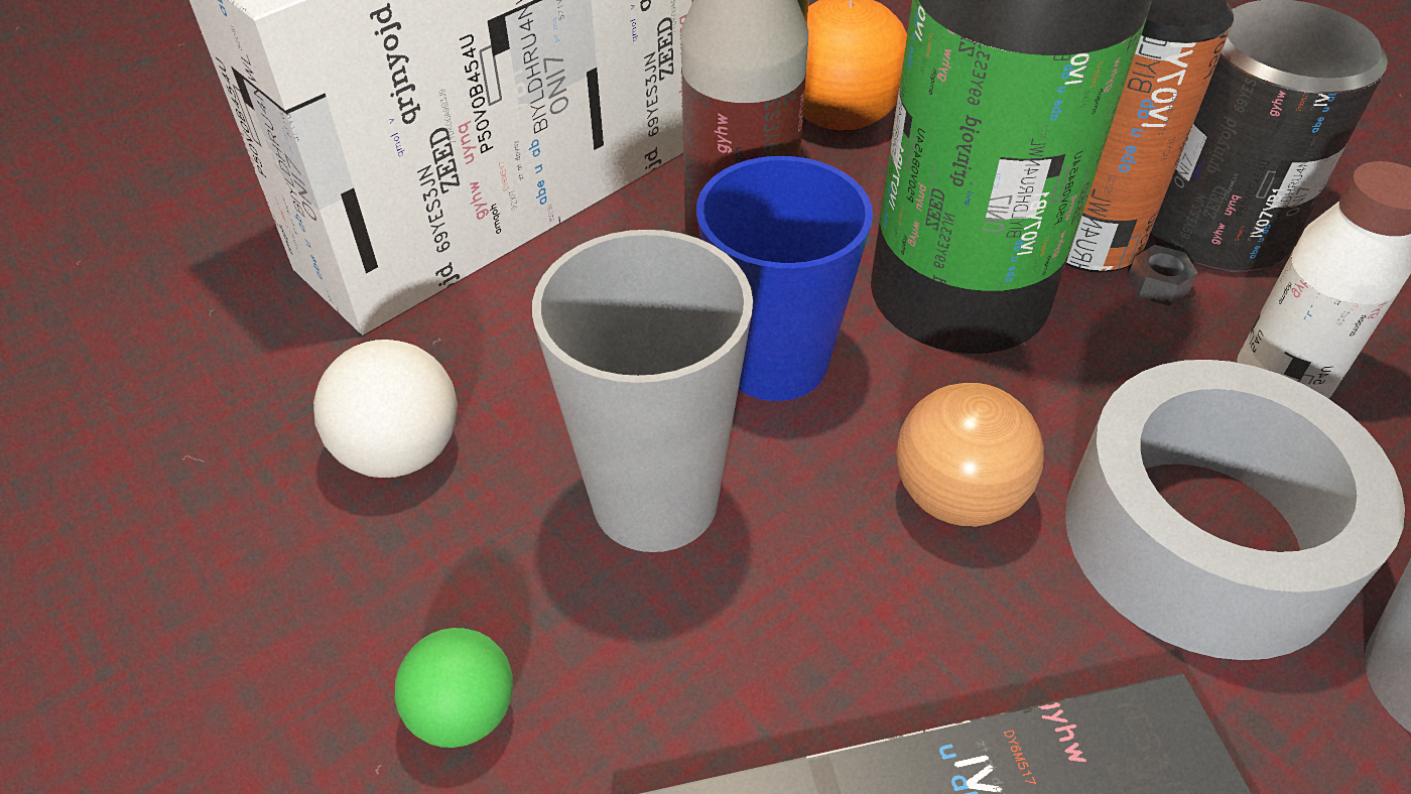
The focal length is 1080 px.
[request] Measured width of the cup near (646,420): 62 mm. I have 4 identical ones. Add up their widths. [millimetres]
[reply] 248 millimetres.
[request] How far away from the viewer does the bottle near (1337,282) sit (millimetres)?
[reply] 409 millimetres.
